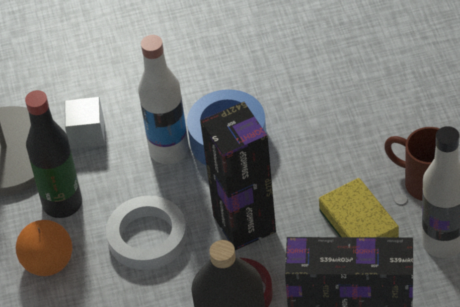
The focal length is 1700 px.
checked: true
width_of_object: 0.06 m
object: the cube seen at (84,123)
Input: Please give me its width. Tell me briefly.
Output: From what you told me, 0.06 m.
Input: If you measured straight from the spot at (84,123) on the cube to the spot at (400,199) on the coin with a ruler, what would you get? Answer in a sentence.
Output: It comes to 0.5 m.
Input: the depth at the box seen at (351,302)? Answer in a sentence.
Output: It's 2.23 m away.
